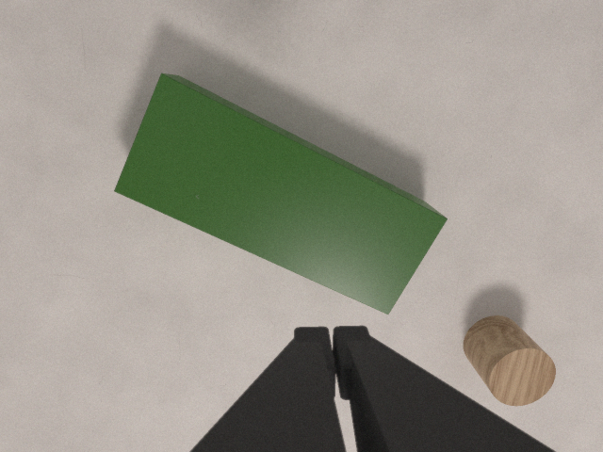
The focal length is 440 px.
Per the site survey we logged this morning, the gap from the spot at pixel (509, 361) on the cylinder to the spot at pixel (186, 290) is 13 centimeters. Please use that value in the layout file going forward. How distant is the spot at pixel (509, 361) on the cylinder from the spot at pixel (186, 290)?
13 centimeters
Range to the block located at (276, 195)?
14.5 centimeters
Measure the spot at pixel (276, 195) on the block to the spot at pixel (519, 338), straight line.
11.3 centimeters
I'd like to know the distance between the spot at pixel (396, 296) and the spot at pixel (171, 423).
12.1 centimeters
